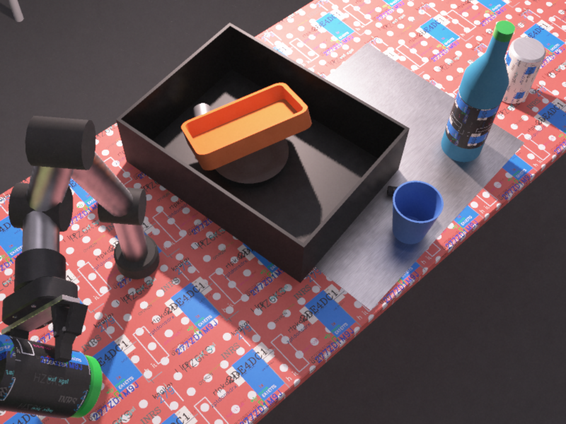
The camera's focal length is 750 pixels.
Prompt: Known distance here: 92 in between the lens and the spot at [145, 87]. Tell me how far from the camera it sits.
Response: 92 in

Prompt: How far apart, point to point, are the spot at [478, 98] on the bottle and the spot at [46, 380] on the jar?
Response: 33 in

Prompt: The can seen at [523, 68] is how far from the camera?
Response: 54 in

